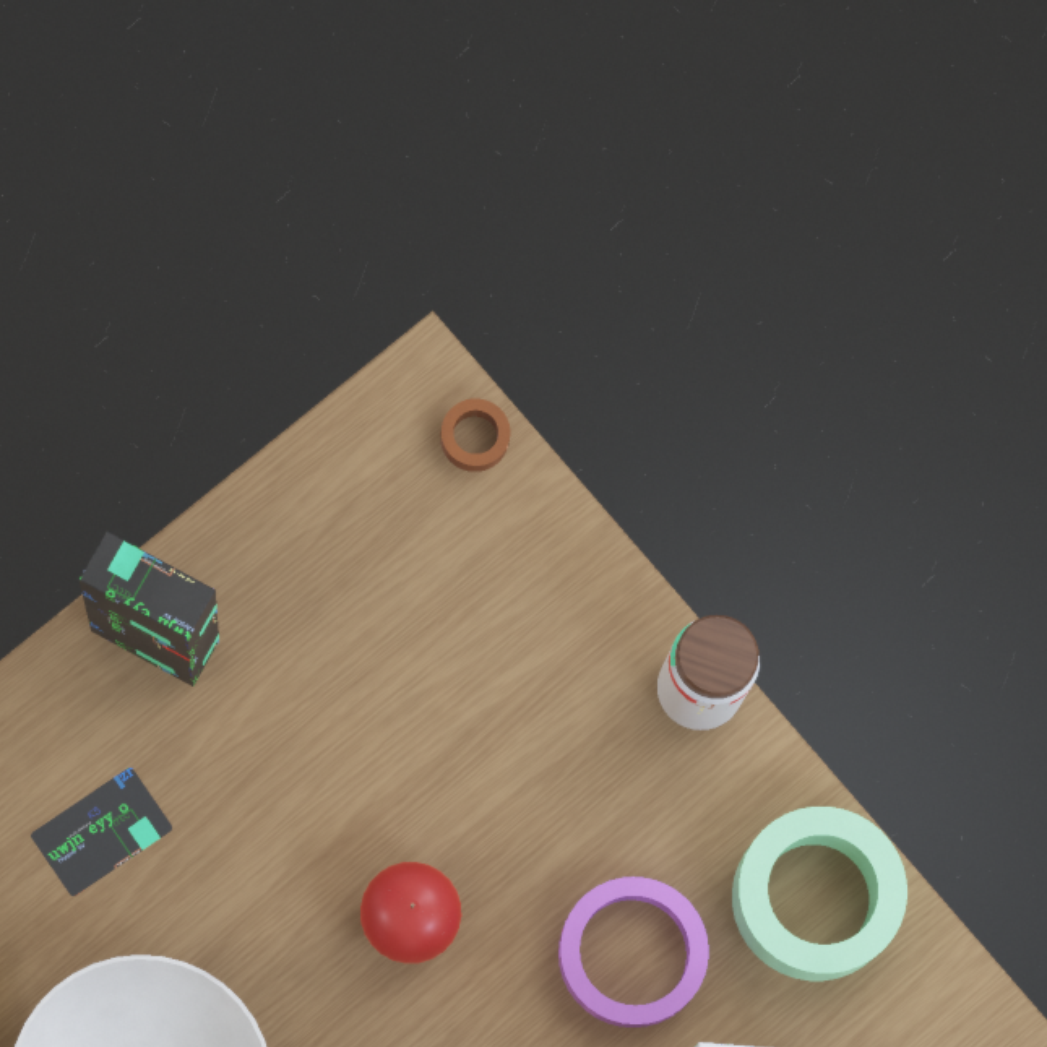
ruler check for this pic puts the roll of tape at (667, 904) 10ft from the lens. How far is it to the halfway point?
5ft.
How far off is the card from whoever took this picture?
Approximately 10.1ft.
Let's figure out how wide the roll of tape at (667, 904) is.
Approximately 0.4ft.
